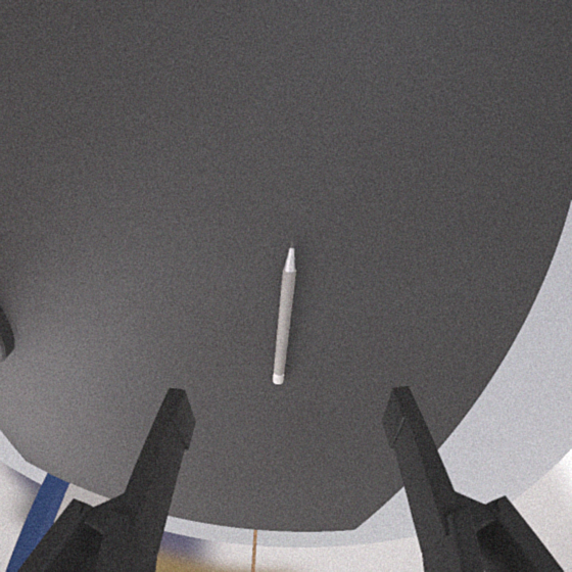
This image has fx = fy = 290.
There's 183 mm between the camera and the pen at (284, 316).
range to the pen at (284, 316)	183 mm.
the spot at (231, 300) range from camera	187 mm.
